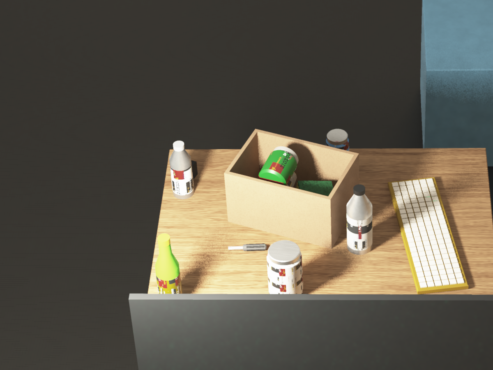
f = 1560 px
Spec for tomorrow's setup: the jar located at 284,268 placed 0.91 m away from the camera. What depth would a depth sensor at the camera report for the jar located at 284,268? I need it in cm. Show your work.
True size ≈ 8.6 cm
Opposite edges: (267, 268), (302, 266)
Size in pixels = sqrt((302 - 267)^2 + (268 - 266)^2) = 35 px
Depth = focal length * true size / size in pixels = 1560 * 8.6 / 35 = 383.3 cm
